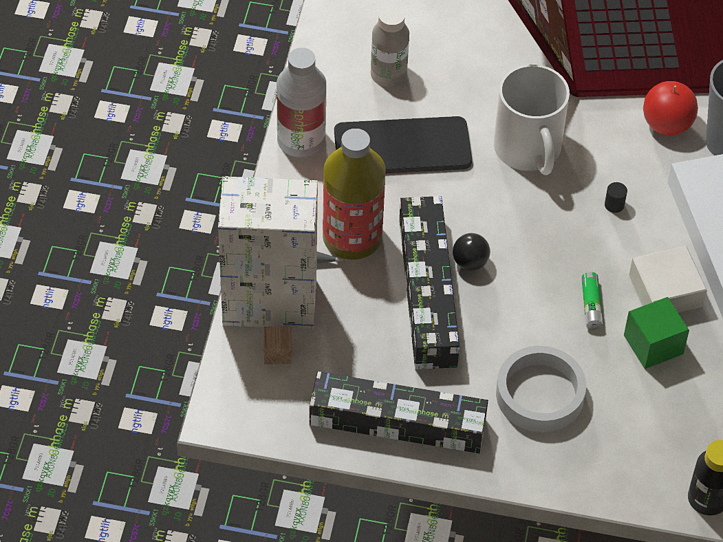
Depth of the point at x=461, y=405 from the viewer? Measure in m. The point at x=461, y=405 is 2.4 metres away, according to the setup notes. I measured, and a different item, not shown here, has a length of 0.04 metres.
2.4 metres.
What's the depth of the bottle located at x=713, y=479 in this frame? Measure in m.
Around 2.32 metres.
